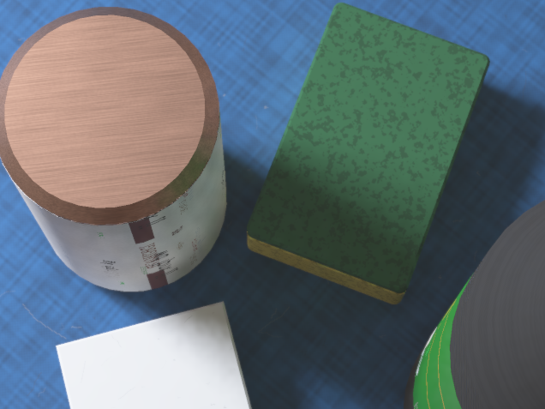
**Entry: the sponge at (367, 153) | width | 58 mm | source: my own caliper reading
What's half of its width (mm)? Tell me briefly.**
Going by the figure you gave, it's 29 mm.

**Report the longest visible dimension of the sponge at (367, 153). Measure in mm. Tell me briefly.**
Along its longest axis, the sponge at (367, 153) measures 93 mm.

